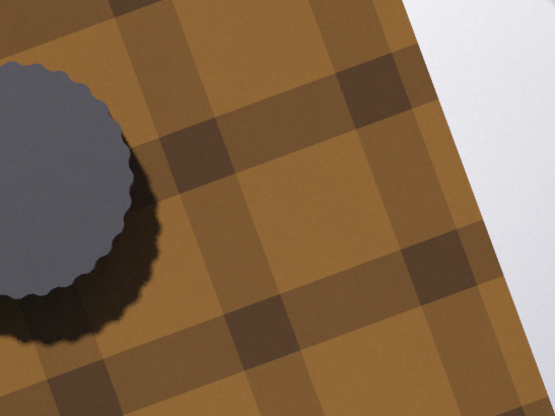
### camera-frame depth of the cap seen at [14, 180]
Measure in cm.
55.9

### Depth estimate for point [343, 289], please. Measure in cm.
58.4

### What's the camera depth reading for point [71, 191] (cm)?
56

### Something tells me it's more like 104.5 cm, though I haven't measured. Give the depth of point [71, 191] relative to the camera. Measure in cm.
56

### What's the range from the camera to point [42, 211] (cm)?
56

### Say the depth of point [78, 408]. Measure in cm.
58.2

